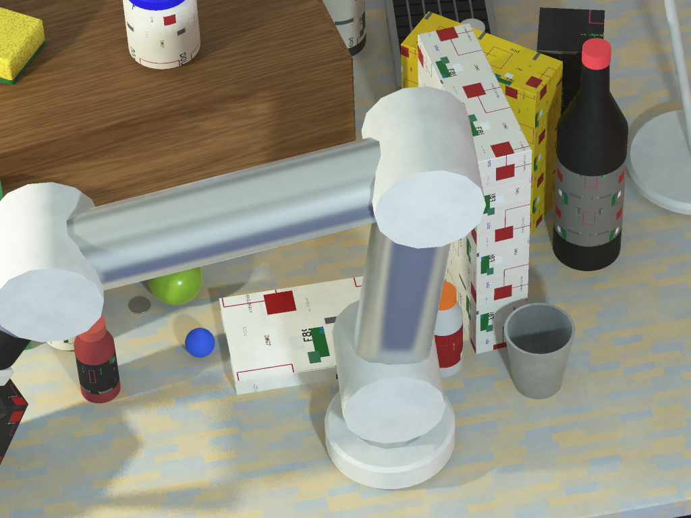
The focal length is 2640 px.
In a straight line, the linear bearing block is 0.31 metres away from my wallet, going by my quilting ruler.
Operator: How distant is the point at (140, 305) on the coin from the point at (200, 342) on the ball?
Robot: 0.11 metres
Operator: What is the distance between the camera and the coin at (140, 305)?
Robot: 2.92 metres
